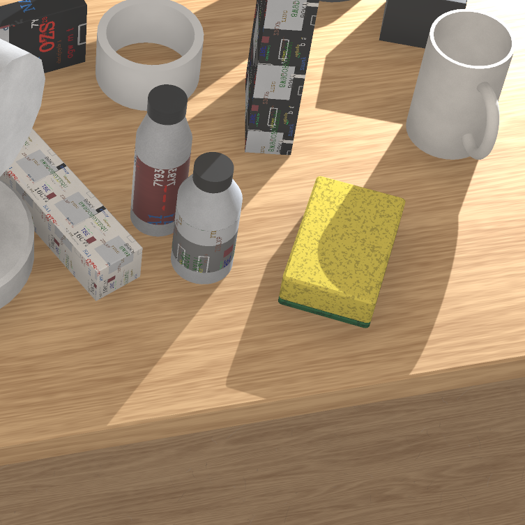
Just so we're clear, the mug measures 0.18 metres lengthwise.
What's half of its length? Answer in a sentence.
Going by the figure you gave, it's 0.09 metres.
